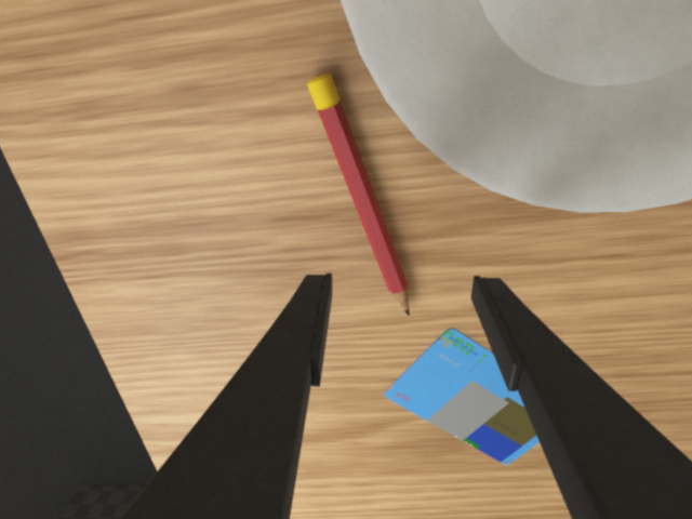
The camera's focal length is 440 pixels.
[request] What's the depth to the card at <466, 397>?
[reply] 0.223 meters
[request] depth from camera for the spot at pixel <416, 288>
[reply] 0.197 meters
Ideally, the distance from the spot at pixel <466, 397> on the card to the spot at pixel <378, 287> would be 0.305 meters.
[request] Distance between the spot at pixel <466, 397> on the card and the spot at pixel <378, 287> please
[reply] 0.078 meters
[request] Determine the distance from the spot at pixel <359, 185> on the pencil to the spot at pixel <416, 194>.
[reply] 0.025 meters
